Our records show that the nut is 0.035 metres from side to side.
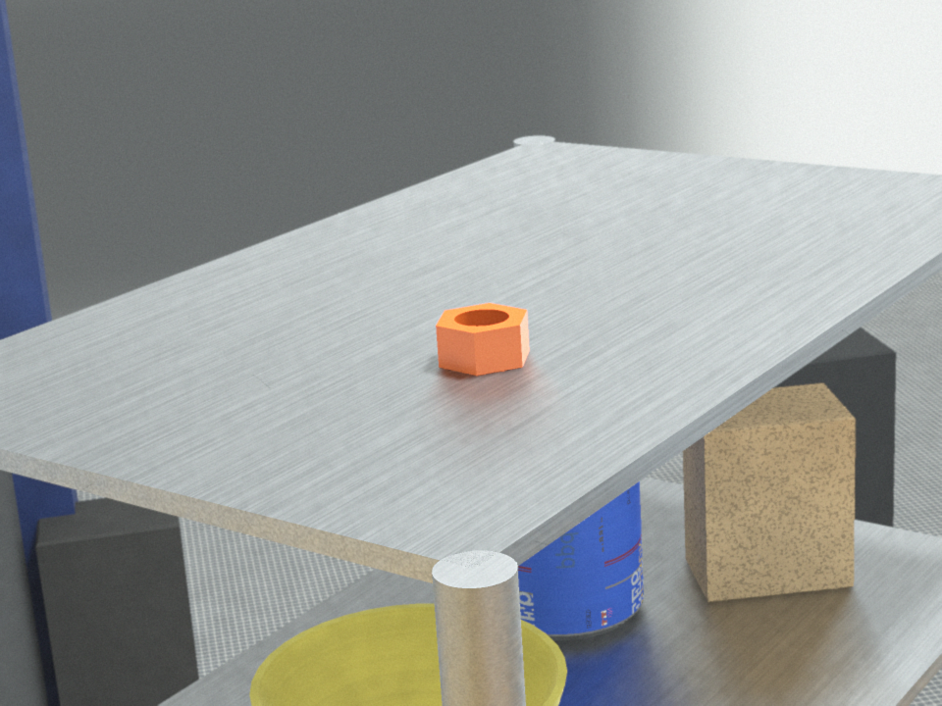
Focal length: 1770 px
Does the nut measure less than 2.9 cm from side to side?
No
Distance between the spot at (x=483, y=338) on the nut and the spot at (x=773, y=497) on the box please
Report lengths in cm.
30.1 cm
